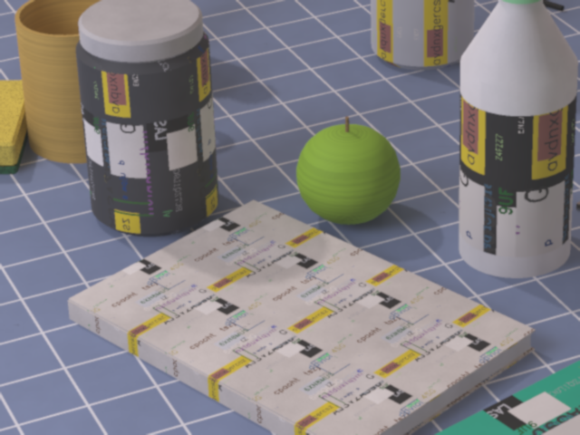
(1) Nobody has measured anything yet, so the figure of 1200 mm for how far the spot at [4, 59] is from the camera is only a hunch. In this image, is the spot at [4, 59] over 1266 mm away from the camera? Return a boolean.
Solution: True
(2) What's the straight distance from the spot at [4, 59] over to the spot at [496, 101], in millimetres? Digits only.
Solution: 491
